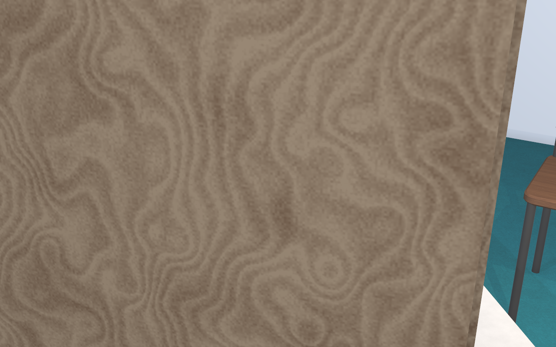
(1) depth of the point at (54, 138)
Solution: Approximately 31.1 centimetres.
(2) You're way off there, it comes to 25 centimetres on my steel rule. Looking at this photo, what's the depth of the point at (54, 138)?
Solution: It's 25 centimetres away.
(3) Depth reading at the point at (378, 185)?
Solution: The depth is 21.6 centimetres.
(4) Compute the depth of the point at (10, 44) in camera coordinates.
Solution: 24 centimetres from the camera.
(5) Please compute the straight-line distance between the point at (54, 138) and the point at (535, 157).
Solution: I get 285.9 centimetres.
